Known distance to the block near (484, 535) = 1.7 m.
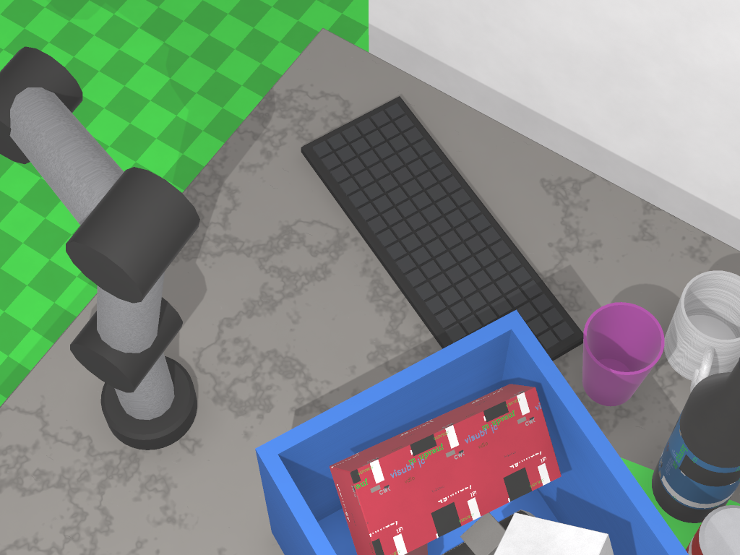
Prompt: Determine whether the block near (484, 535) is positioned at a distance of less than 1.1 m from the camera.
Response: No

